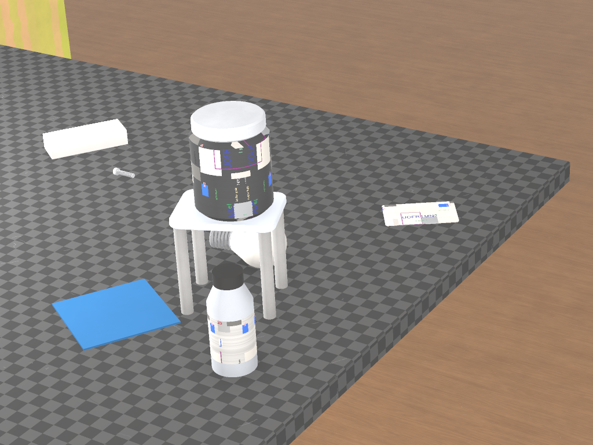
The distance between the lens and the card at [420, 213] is 1.71 m.
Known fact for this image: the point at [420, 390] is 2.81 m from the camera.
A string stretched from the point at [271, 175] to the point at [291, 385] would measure 0.23 m.
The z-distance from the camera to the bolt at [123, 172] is 1.94 m.
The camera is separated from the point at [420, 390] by 2.81 m.
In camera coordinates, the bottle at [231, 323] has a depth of 1.47 m.
